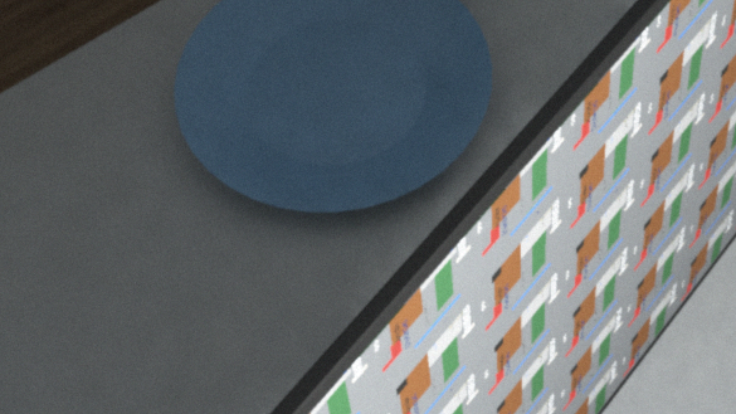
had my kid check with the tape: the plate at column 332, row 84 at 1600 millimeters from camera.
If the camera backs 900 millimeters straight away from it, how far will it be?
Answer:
2500 millimeters
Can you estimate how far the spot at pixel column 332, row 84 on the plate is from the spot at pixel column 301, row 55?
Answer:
49 millimeters
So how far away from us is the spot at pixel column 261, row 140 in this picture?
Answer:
1571 millimeters
